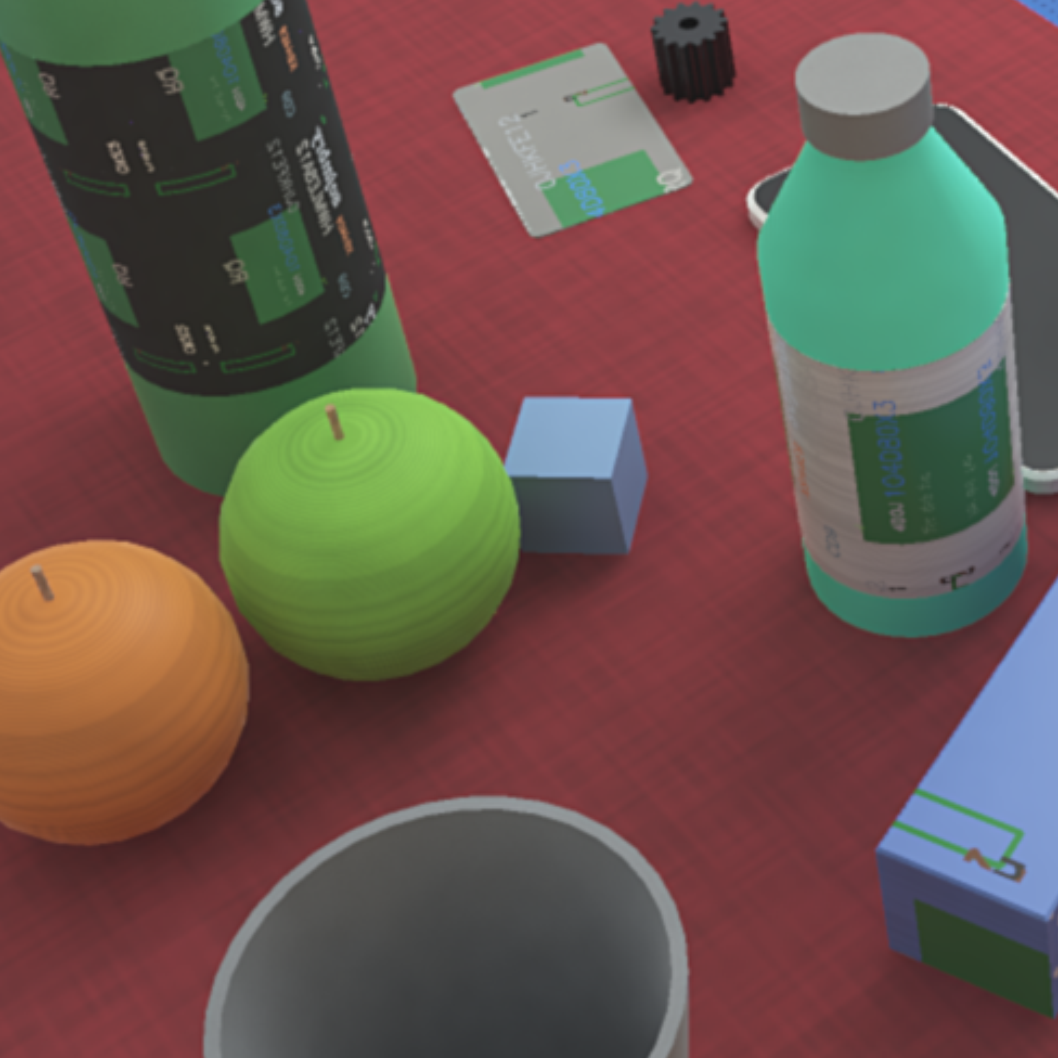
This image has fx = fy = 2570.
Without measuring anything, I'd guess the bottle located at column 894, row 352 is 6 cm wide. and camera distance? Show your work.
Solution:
Real size ≈ 5.7 cm
Edges: (772, 349), (1010, 320)
Size in the image = √((1010 − 772)² + (349 − 320)²) = 240 px
Depth = focal length × real size ÷ size in the image = 2570 × 5.7 ÷ 240 = 61.0 cm
